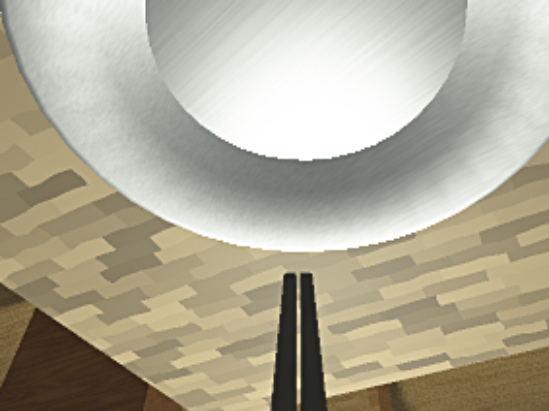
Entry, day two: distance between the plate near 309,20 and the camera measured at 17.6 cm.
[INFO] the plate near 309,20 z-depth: 17.6 cm
